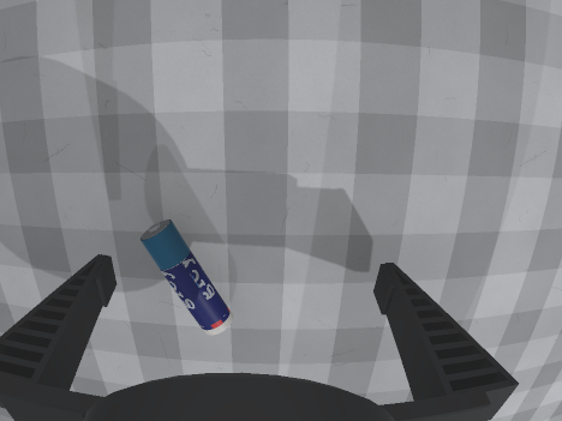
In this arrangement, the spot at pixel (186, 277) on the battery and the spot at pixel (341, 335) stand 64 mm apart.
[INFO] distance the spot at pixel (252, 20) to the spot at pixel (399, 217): 76 mm
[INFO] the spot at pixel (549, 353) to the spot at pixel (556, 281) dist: 49 mm
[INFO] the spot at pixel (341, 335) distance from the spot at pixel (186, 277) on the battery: 64 mm
